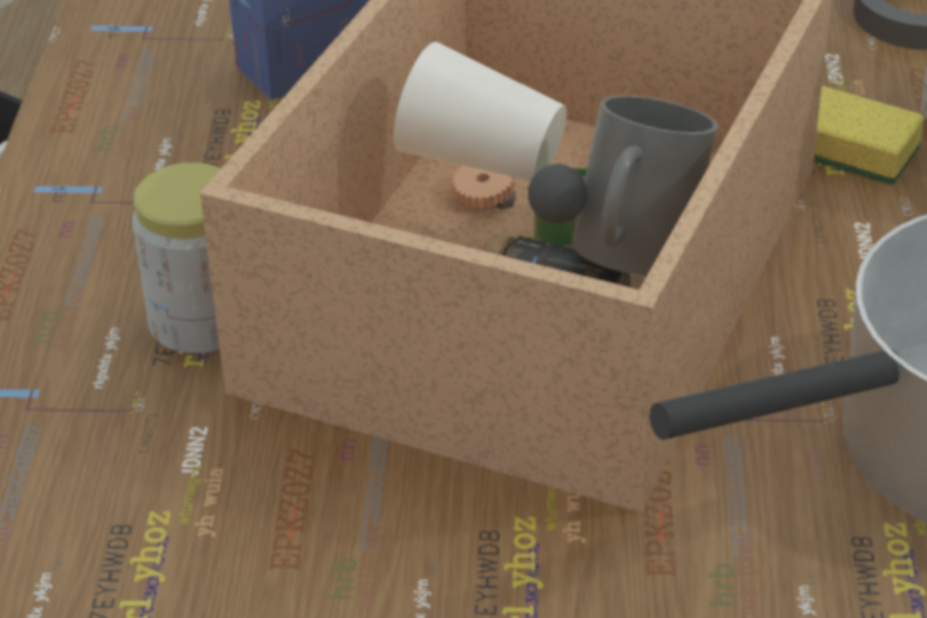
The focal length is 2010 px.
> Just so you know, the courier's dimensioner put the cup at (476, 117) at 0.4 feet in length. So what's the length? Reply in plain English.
Along its longest axis, the cup at (476, 117) measures 0.4 feet.
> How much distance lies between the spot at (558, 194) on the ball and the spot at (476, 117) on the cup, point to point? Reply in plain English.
Going straight from the spot at (558, 194) on the ball to the spot at (476, 117) on the cup covers 0.4 feet.
